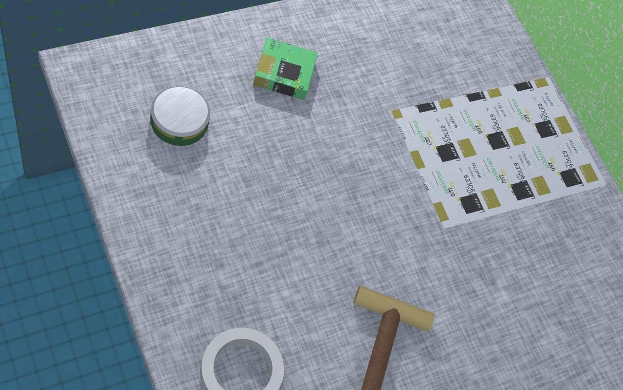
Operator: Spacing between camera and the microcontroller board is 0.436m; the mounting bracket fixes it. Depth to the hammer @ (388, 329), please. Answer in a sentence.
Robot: The hammer @ (388, 329) sits about 1.212m away.
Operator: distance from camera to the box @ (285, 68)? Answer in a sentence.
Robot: It's roughly 1.371m from the lens.
